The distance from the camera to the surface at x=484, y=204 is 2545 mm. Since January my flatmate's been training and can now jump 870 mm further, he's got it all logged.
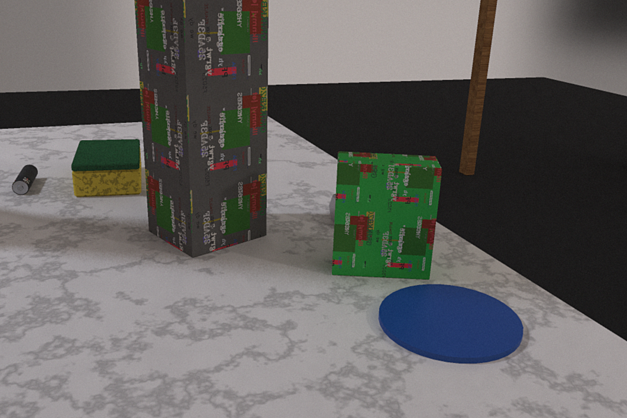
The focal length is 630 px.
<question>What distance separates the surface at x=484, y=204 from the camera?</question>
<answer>The distance from the camera to the surface at x=484, y=204 is 2545 mm.</answer>
